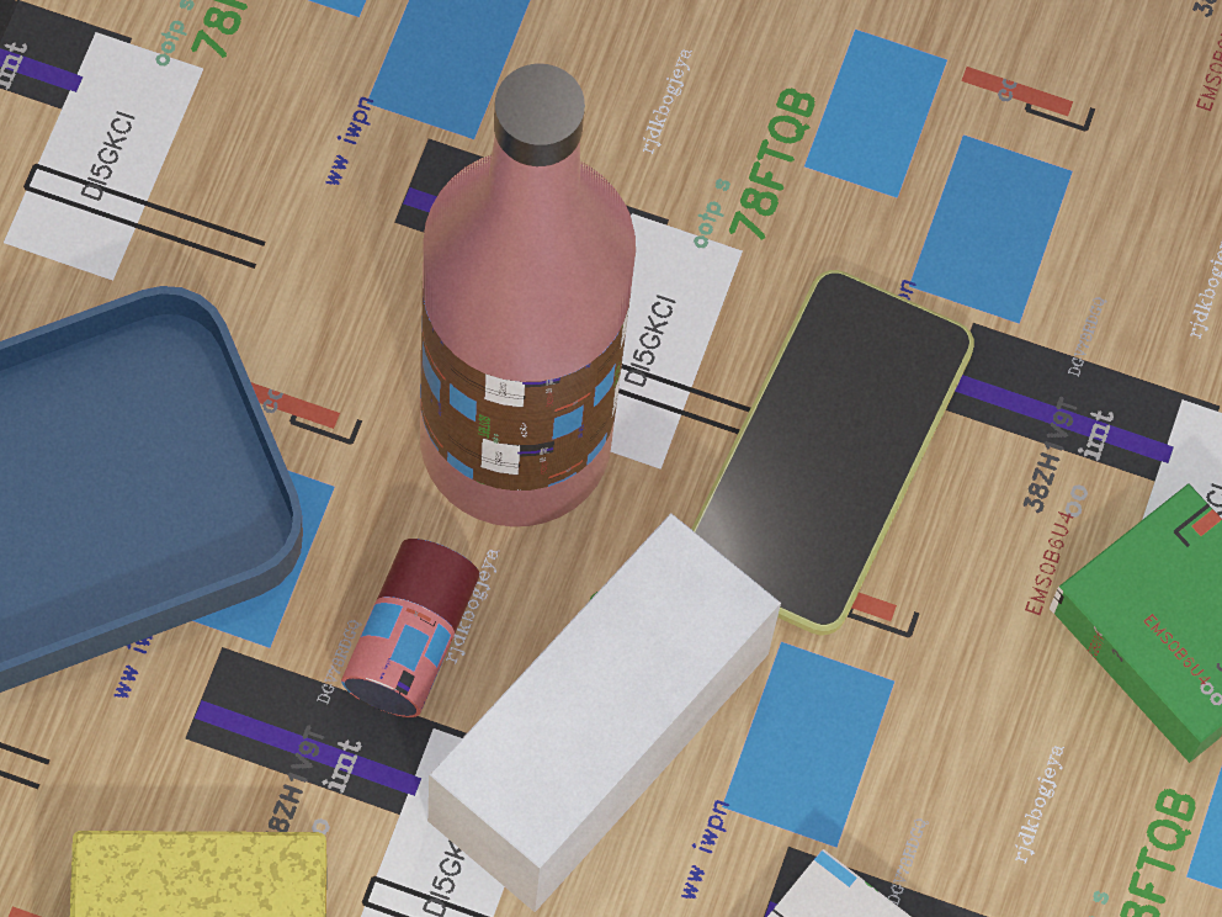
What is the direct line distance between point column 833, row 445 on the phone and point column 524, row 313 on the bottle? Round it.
0.2 metres

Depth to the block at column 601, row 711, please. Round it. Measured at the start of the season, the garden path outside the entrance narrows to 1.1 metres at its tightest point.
1.7 metres

